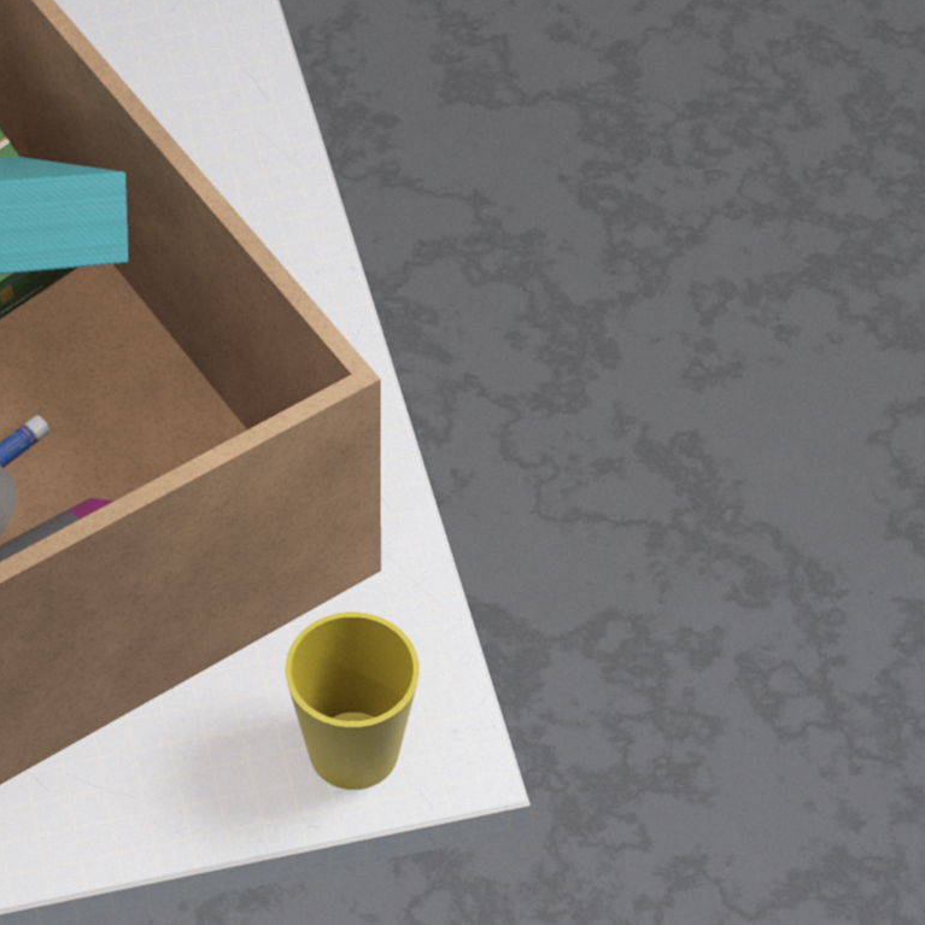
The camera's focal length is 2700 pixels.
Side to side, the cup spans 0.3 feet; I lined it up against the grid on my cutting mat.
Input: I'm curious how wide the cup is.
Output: 0.3 feet
